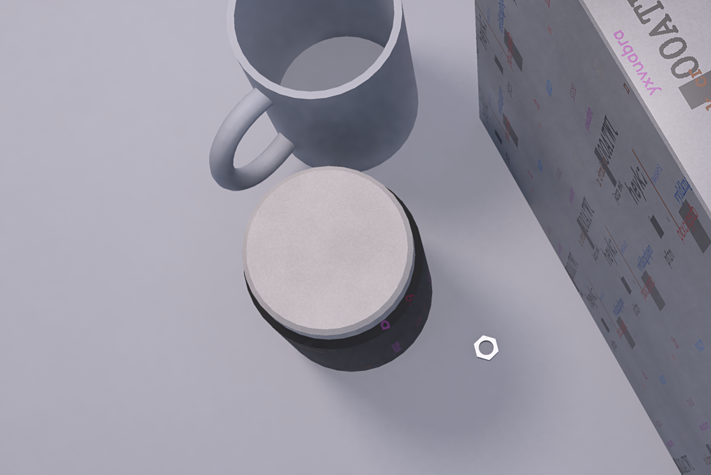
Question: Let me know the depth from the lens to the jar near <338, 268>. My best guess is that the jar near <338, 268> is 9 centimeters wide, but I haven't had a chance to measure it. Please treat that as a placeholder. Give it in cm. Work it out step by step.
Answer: Real span ≈ 7.1 cm
Edge pixels: (249, 293), (423, 246)
Span in pixels = √((423 − 249)² + (293 − 246)²) = 180 px
Focal length ≈ 1350 px
Depth = focal length × real span ÷ span in pixels = 1350 × 7.1 ÷ 180 = 53.2 cm
